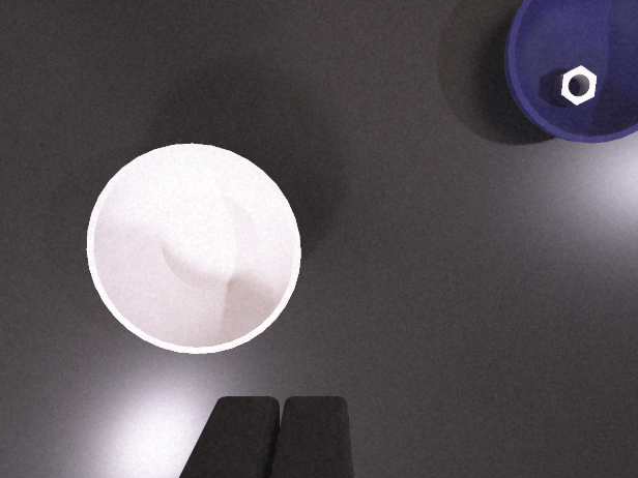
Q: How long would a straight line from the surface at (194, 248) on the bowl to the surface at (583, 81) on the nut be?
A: 21.1 centimeters
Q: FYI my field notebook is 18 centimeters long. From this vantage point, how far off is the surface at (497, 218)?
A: 24.5 centimeters
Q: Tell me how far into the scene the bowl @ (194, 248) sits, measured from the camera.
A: 24.2 centimeters
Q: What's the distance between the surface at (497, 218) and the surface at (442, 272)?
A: 4 centimeters
